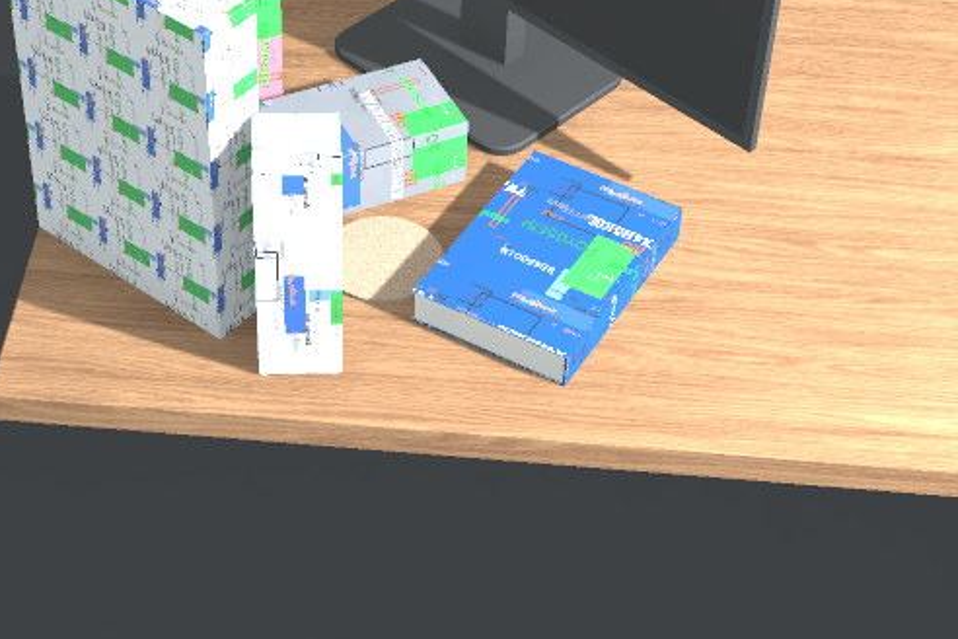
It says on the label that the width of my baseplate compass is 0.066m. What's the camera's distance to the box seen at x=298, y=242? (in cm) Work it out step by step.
Real size ≈ 6.1 cm
Edges: (256, 243), (341, 243)
Apparent size = 341 − 256 = 85 px
Focal length ≈ 2170 px
Distance = focal length × real size / apparent size = 2170 × 6.1 / 85 = 155.7 cm
